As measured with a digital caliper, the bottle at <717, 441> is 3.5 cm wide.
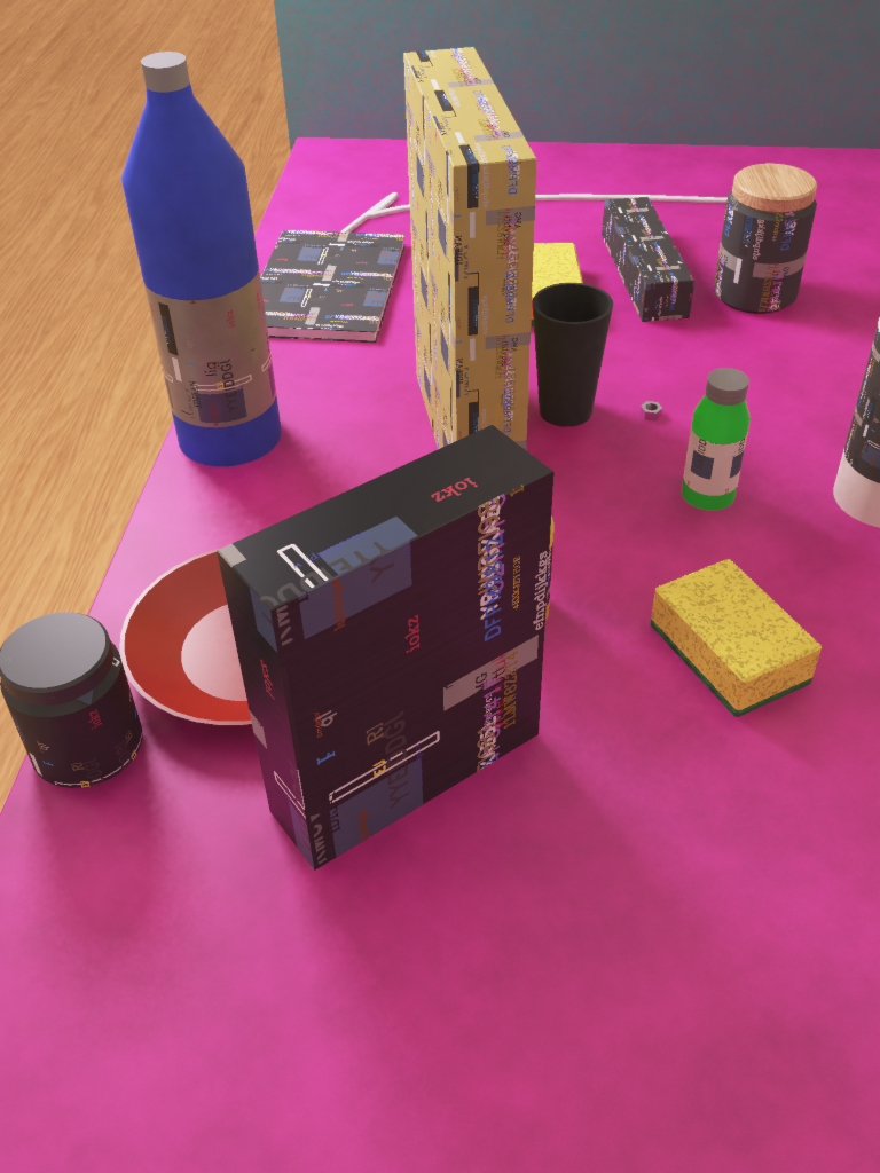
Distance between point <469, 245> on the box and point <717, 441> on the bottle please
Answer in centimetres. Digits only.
21.3
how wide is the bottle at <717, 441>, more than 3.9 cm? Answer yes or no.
No
